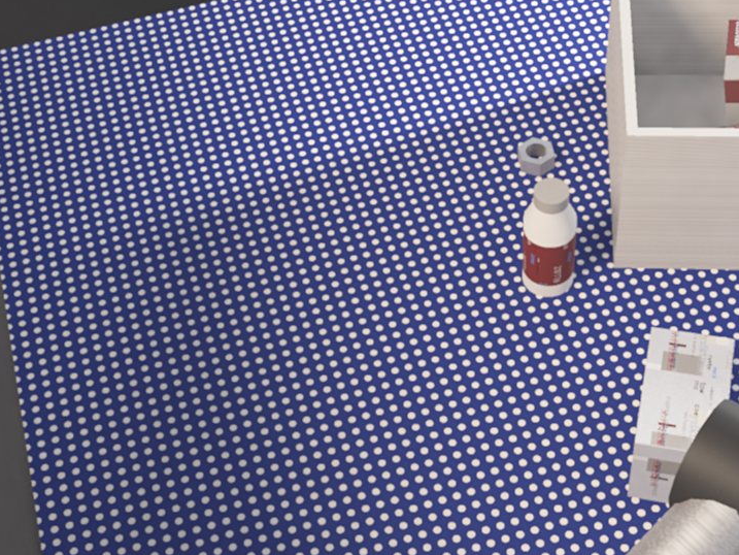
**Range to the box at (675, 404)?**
about 1089mm

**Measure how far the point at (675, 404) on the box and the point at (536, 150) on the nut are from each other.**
about 365mm

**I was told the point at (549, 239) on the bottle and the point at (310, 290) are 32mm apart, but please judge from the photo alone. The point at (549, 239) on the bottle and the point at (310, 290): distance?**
about 228mm

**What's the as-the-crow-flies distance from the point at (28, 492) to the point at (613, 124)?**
about 612mm

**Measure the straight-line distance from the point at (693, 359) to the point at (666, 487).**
about 102mm

